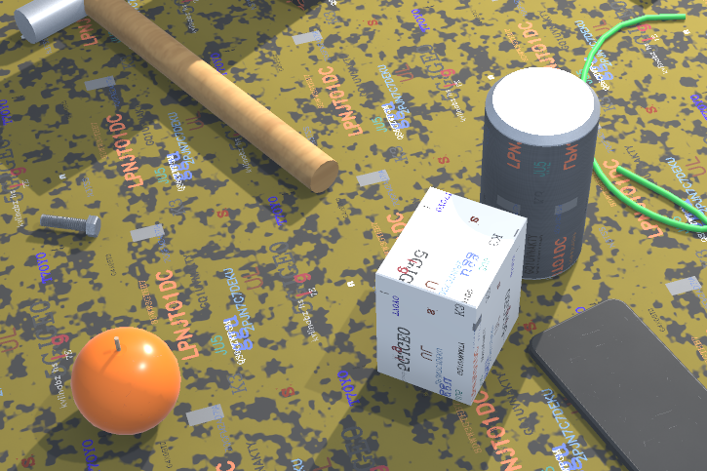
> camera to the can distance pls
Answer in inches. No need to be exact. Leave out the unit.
33
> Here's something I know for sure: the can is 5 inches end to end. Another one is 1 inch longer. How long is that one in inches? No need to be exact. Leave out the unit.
6
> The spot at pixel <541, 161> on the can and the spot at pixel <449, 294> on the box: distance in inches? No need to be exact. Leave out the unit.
4
